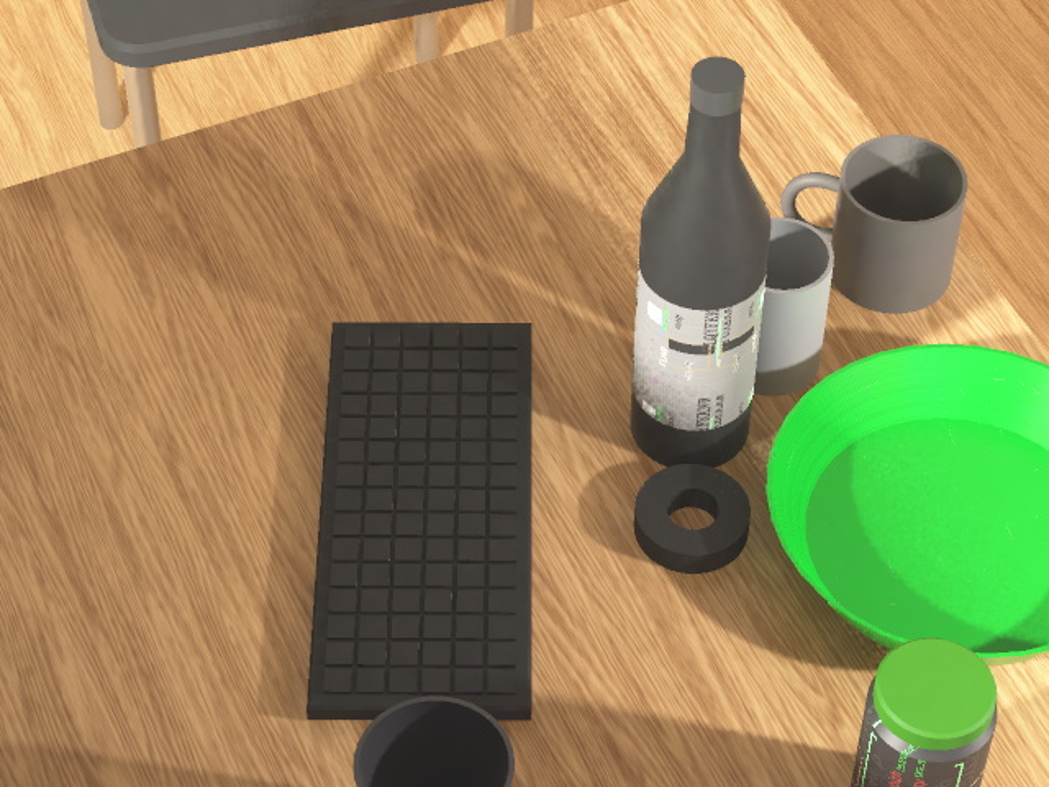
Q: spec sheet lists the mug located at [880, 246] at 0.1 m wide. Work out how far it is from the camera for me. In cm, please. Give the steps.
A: Real size ≈ 10.0 cm (given)
Opposite edges: (835, 255), (966, 188)
Apparent size = √((966 − 835)² + (255 − 188)²) = 147 px
Focal length ≈ 2650 px
Distance from the camera = focal length × real size ÷ apparent size = 2650 × 10.0 ÷ 147 = 180.3 cm
